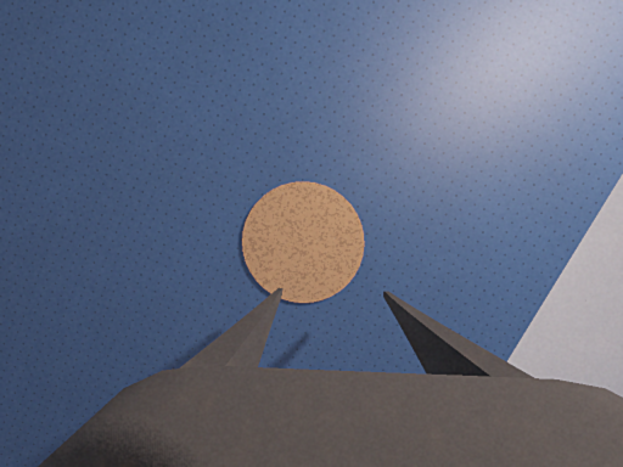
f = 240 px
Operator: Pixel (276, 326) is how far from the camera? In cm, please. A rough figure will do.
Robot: 21 cm
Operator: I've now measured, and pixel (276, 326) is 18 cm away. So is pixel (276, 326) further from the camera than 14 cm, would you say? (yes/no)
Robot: yes
